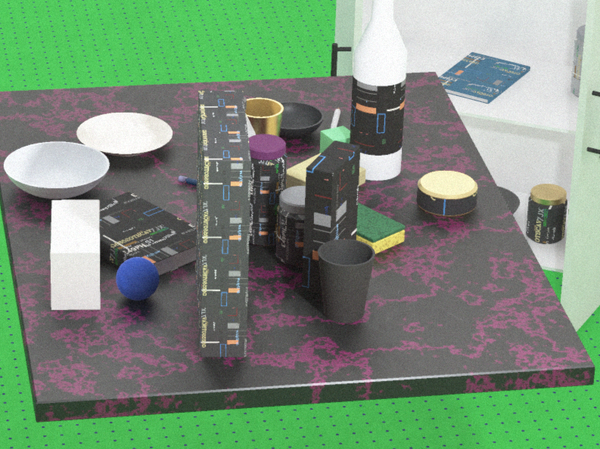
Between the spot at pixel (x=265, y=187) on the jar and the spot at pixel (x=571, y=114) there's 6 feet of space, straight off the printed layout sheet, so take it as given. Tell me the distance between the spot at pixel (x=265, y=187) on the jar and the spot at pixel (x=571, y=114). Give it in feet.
As the crow flies, the spot at pixel (x=265, y=187) on the jar to the spot at pixel (x=571, y=114) is 6 feet.

